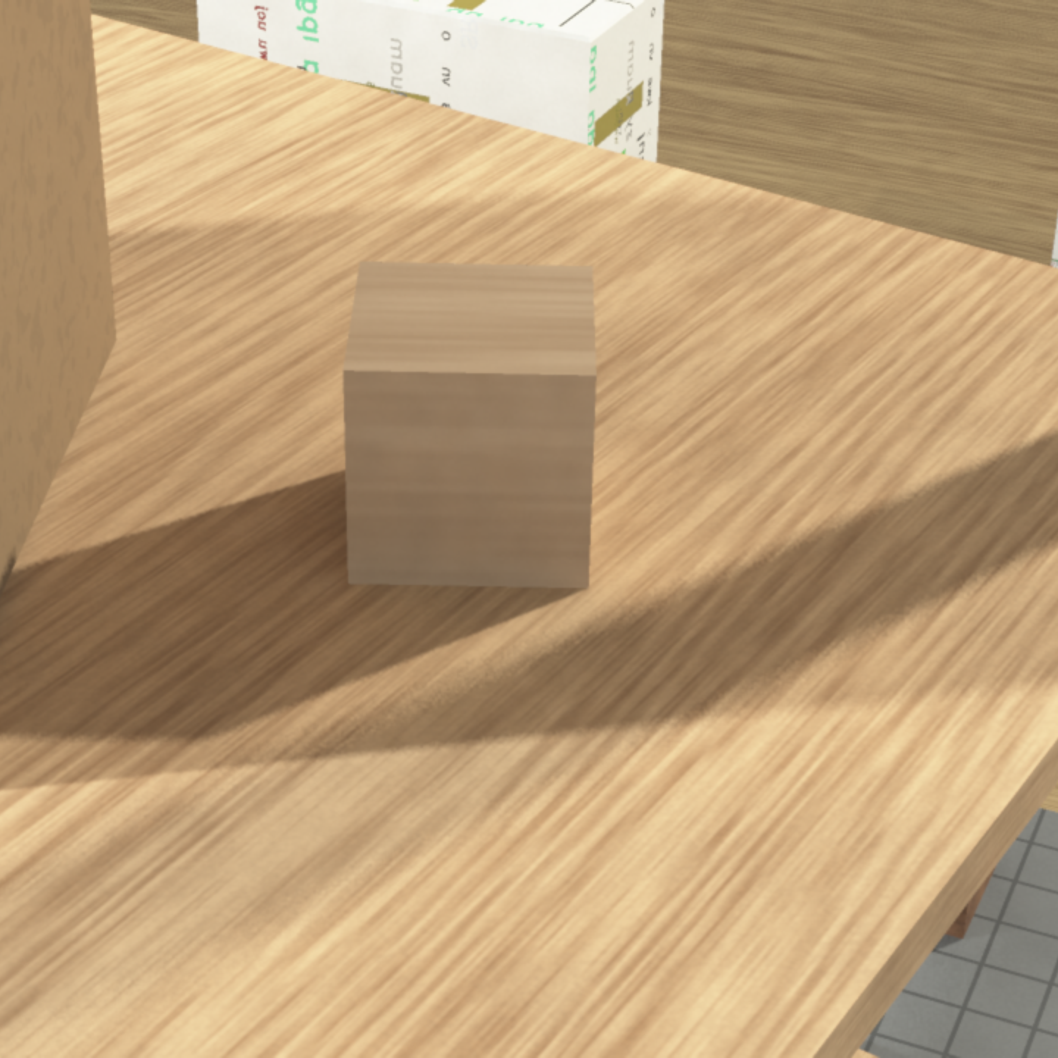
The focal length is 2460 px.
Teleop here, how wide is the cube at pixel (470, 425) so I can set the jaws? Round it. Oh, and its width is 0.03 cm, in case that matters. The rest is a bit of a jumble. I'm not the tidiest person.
About 0.03 m, going by the photo. Is 0.03 cm a typo?
